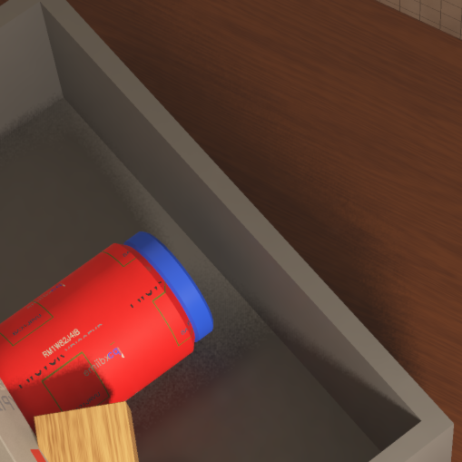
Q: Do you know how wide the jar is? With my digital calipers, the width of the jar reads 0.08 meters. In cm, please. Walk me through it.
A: Actual size ≈ 8.0 cm (from the question)
There's nothing to calculate: the width is 8.0 cm.
